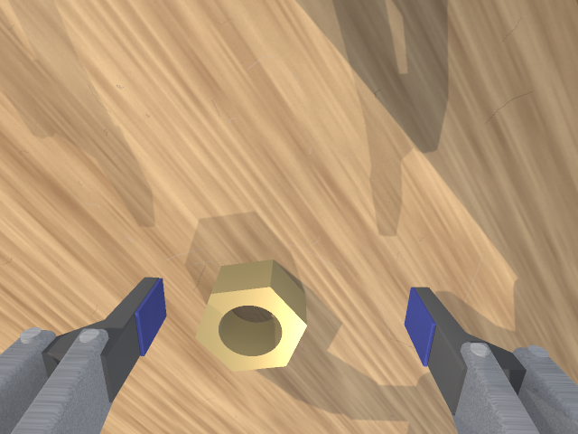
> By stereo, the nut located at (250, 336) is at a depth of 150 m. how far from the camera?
It looks closer to 151 millimeters, so I'd double-check that 150 m.
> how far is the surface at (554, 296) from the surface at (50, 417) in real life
181 millimeters
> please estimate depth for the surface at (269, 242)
144 millimeters
